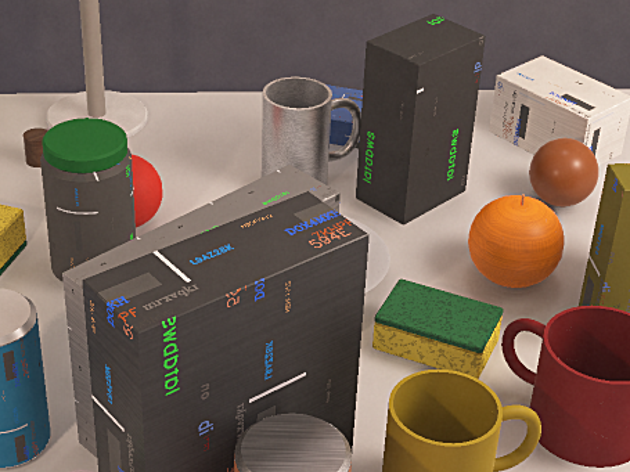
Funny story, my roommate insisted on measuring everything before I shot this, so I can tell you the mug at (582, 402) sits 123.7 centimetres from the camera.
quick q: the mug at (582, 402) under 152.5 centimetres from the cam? yep
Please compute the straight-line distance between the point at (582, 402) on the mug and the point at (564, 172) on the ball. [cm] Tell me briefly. It comes to 46.5 centimetres.
